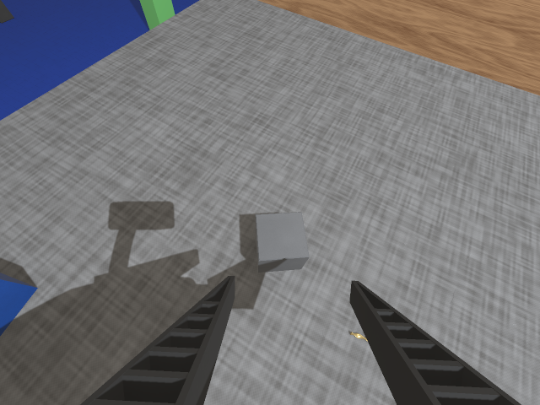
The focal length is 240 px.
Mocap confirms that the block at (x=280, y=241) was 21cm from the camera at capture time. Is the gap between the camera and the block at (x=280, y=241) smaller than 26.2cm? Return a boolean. True
